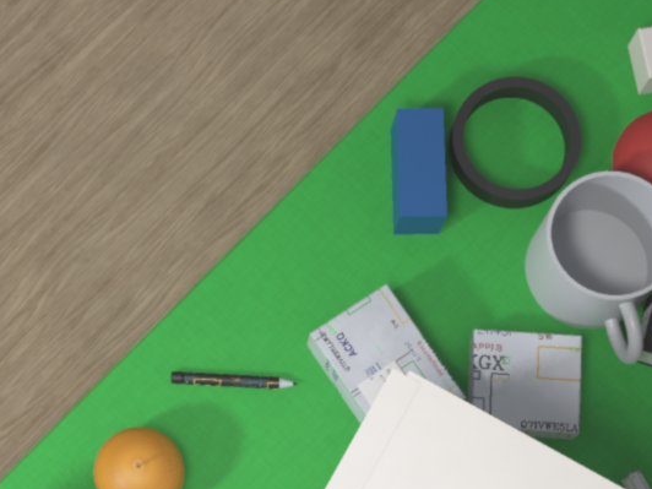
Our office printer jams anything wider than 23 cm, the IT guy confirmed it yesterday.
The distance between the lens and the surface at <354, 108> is 230 cm.
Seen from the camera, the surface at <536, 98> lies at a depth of 148 cm.
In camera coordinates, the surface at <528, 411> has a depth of 141 cm.
